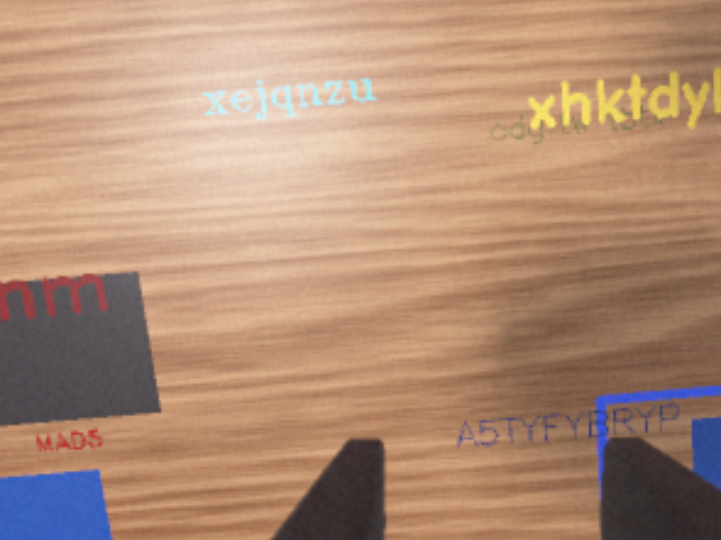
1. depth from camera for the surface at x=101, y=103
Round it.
0.21 m
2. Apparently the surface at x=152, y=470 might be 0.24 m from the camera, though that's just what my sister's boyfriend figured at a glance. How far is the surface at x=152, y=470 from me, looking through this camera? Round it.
0.22 m
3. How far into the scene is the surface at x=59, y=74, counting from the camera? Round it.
0.21 m
